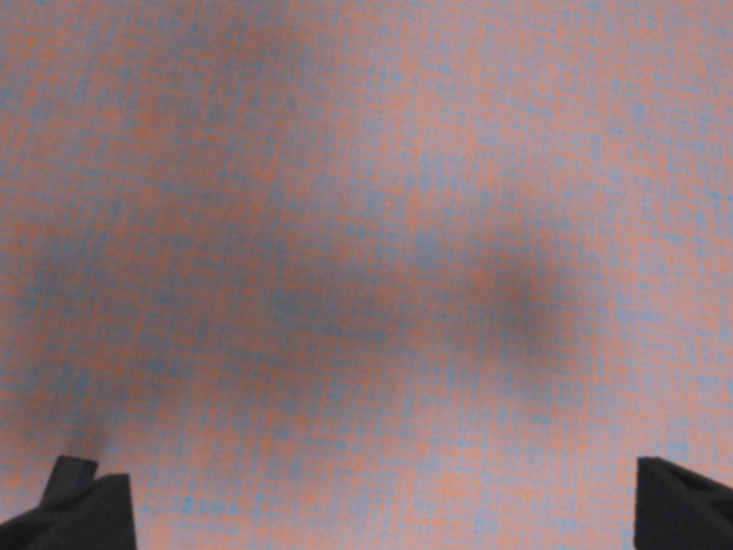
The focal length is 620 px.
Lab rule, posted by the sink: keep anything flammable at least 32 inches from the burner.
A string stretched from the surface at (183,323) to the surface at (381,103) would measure 3.5 inches.
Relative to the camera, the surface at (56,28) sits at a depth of 7 inches.
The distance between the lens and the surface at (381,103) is 7.4 inches.
